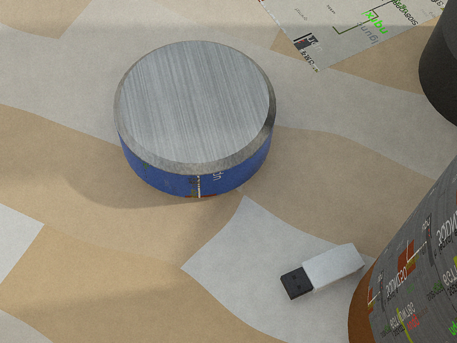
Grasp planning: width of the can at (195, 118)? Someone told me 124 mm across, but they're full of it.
83 mm

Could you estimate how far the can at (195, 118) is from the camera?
278 mm

